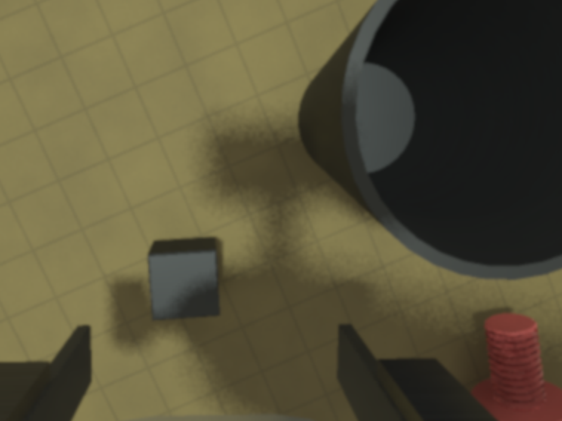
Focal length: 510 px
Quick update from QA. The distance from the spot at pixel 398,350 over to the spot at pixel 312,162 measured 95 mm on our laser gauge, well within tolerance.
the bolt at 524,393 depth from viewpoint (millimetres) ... 221
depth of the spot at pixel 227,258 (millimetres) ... 223
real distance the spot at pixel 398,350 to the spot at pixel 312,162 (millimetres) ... 95
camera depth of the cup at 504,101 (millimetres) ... 166
